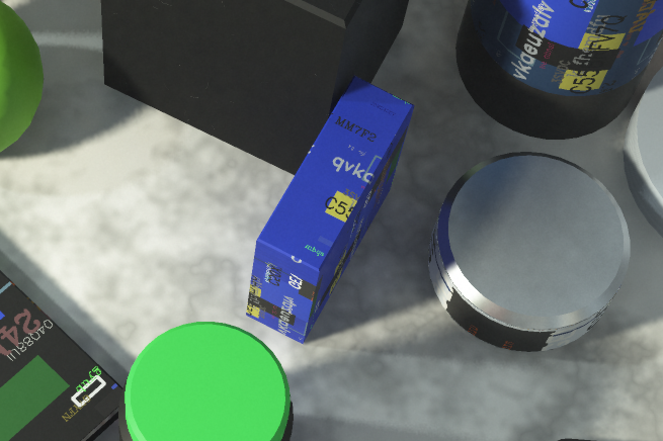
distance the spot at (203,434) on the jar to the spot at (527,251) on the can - 188 millimetres
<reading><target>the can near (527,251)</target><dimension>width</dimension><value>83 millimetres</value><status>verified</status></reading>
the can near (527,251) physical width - 83 millimetres
